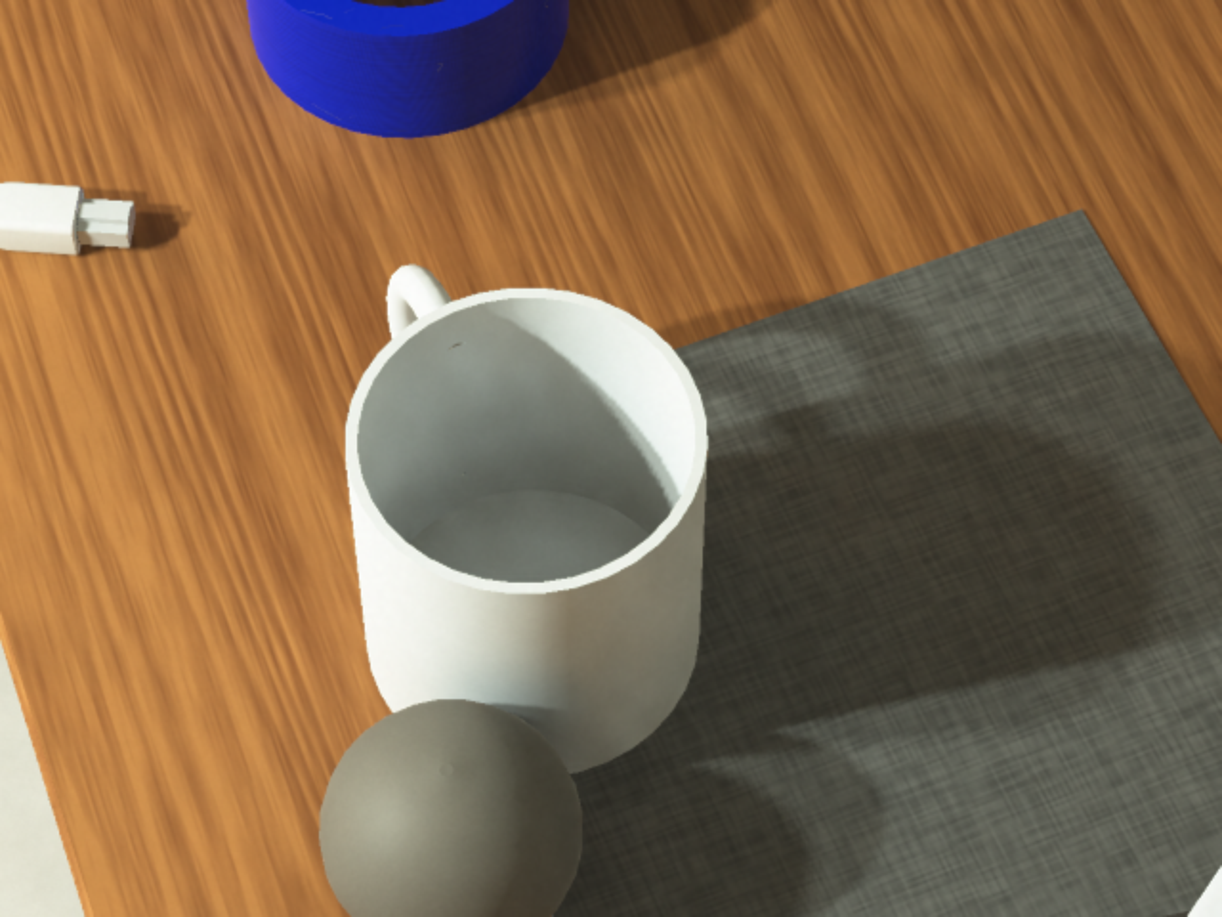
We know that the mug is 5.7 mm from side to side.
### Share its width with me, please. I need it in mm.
Roughly 88 mm. The 5.7 mm figure must have the wrong number or unit.

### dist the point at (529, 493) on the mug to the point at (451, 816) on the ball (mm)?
144 mm

